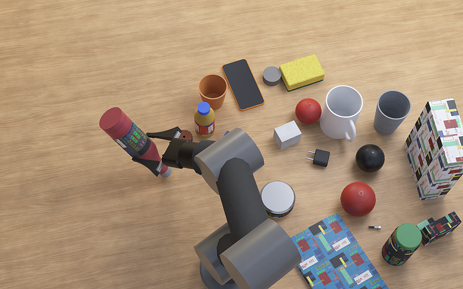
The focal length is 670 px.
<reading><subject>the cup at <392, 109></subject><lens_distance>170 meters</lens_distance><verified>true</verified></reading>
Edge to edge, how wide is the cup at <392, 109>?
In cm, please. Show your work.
170 meters can't be right, so I'll go by the picture.
Depth ~ 165.8 cm
Endpoints: (374, 128), (403, 93)
Size in pixels = sqrt((403 - 374)**2 + (128 - 93)**2) = 45 px
True size = depth * size in pixels / focal length = 165.8 * 45 / 670 = 11.1 cm
